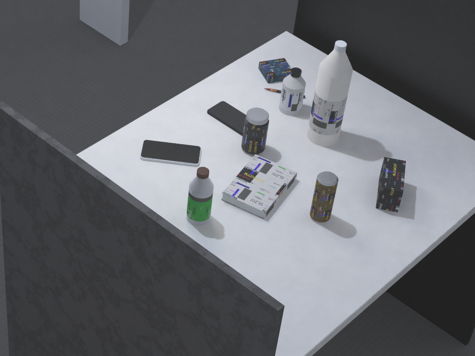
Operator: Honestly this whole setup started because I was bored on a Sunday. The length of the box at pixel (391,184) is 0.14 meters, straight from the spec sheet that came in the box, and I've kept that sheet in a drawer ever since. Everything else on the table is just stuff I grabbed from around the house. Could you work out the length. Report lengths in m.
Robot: 0.14 meters
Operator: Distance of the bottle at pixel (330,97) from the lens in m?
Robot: ~2.96 meters
